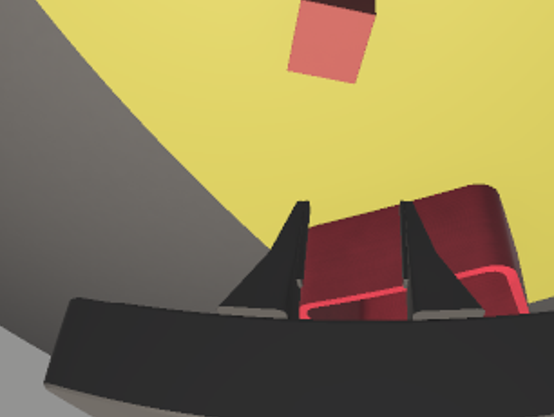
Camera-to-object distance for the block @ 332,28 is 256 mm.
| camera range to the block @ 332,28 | 256 mm |
